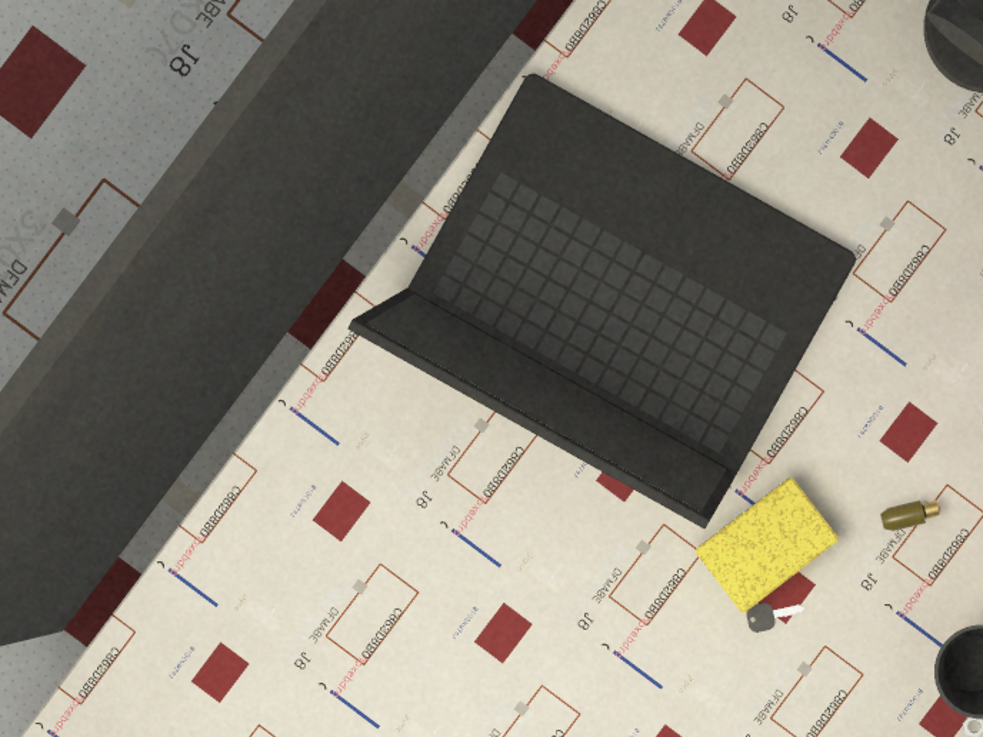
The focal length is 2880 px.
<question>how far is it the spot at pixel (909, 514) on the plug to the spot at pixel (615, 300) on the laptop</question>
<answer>approximately 29 centimeters</answer>
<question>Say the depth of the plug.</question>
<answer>approximately 231 centimeters</answer>
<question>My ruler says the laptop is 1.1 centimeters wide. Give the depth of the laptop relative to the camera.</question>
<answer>approximately 231 centimeters</answer>
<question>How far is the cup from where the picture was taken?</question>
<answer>approximately 232 centimeters</answer>
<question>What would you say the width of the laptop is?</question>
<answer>1.1 centimeters can't be right. It looks like about 30 centimeters.</answer>
